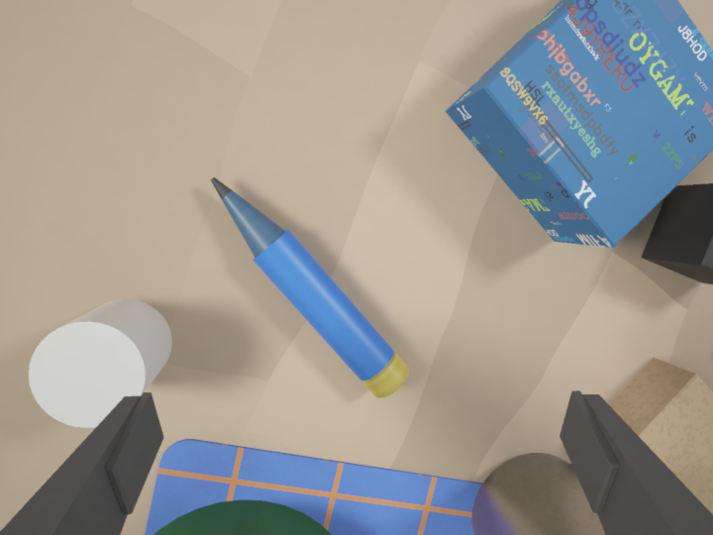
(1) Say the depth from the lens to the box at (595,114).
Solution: 17.5 cm
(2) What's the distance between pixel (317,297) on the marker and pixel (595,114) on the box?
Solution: 11.8 cm
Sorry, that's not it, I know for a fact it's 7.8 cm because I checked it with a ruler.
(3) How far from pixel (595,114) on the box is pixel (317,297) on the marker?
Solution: 7.8 cm
